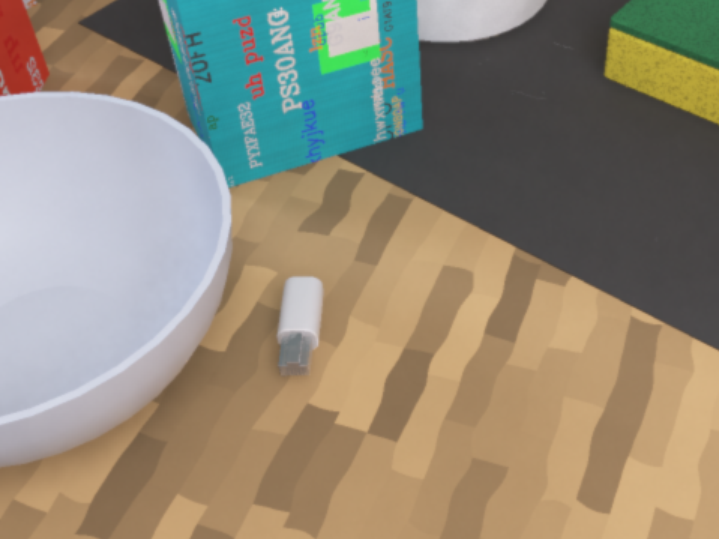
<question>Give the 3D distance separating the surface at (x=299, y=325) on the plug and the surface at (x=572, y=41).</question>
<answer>24.5 centimetres.</answer>
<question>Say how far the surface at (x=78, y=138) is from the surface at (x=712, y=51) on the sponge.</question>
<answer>29.1 centimetres.</answer>
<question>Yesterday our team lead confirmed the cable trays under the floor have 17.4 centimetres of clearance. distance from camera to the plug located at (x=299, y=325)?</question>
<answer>41.3 centimetres.</answer>
